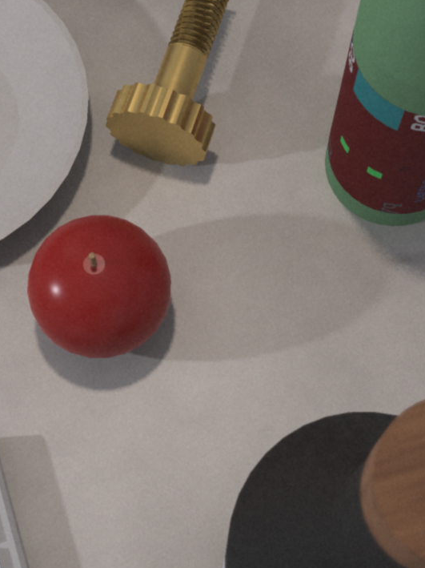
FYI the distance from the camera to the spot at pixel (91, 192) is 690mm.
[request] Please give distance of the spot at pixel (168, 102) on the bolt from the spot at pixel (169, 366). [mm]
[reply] 147
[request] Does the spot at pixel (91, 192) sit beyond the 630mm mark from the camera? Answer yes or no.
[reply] yes
